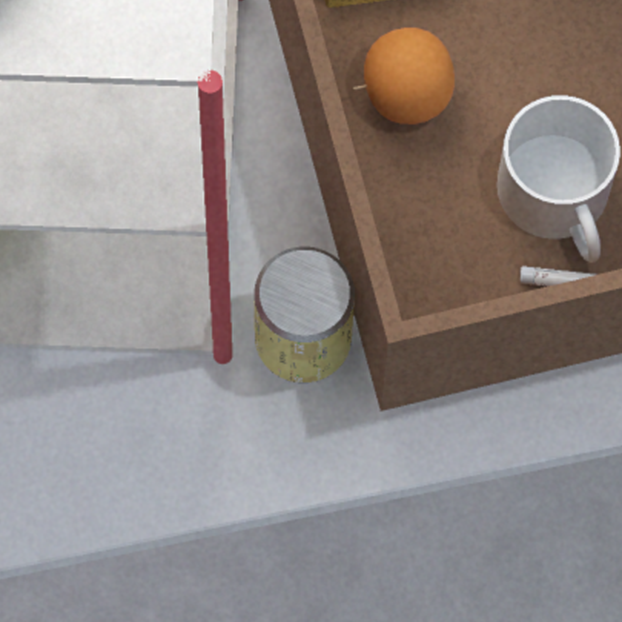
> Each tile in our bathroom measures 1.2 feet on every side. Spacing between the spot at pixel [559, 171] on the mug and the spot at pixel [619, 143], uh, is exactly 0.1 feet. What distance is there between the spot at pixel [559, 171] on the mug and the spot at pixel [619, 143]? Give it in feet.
Based on your figure, 0.1 feet.
